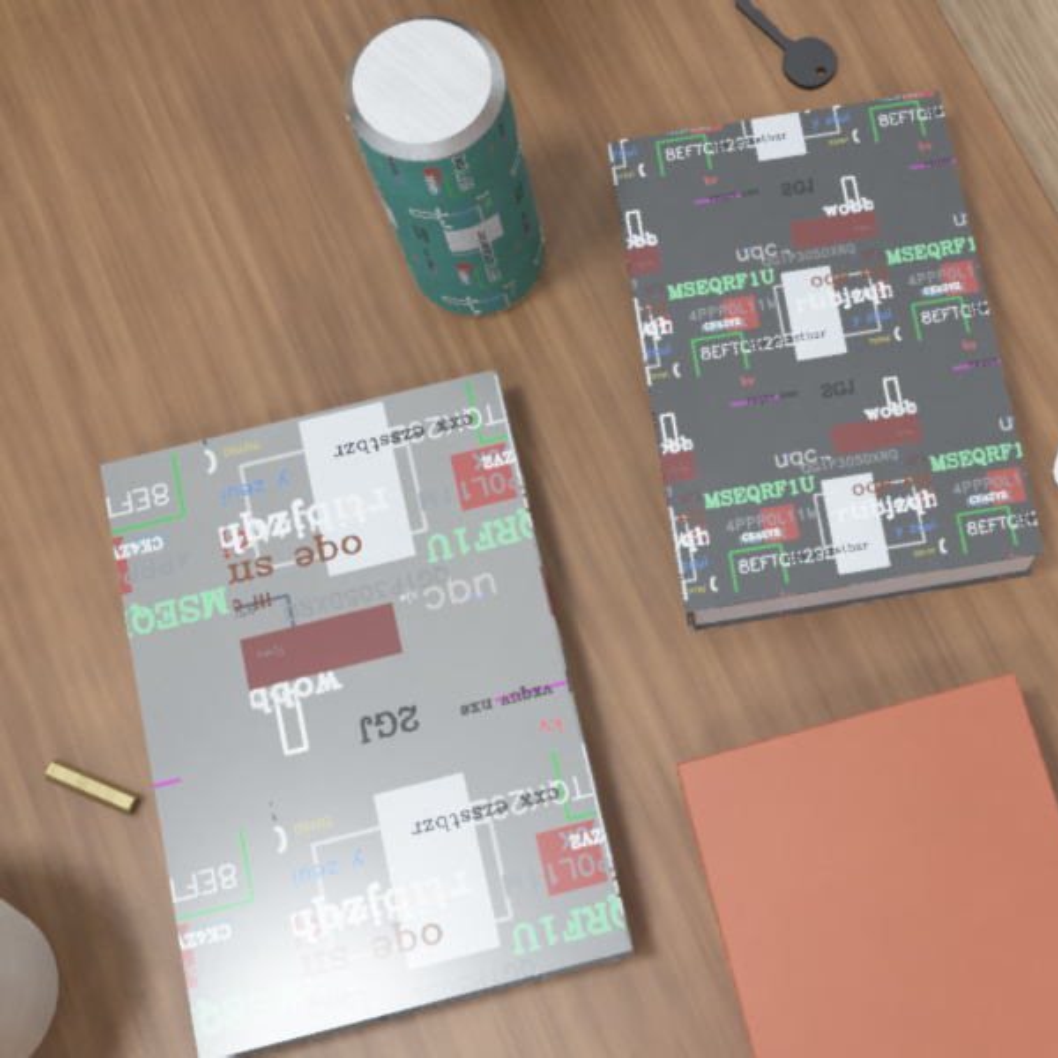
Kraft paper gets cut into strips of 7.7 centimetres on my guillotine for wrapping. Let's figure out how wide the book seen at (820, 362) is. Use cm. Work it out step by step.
Depth ~ 68.3 cm
Endpoints: (649, 387), (992, 329)
Size in pixels = sqrt((992 - 649)**2 + (387 - 329)**2) = 348 px
Focal length ~ 1860 px
Actual size = depth * size in pixels / focal length = 68.3 * 348 / 1860 = 12.8 cm
